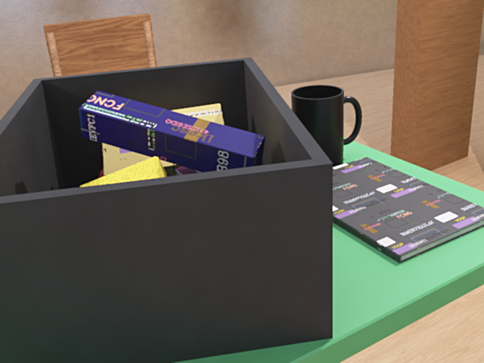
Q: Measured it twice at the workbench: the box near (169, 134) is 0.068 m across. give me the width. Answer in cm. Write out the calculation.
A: Physical size = 6.8 cm (from the question)
So the width is 6.8 cm.
